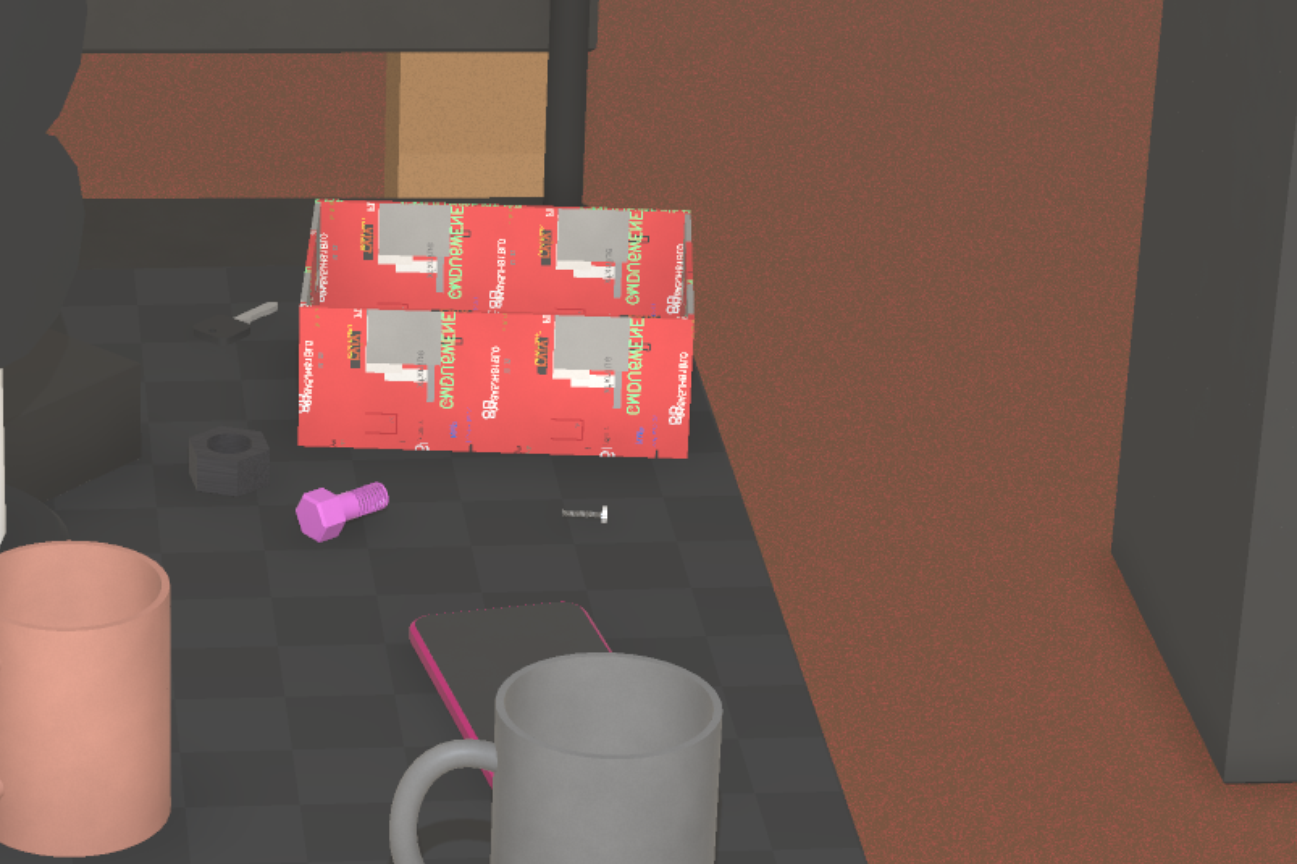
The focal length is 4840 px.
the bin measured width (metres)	0.17
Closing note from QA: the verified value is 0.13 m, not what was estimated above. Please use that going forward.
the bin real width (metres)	0.13
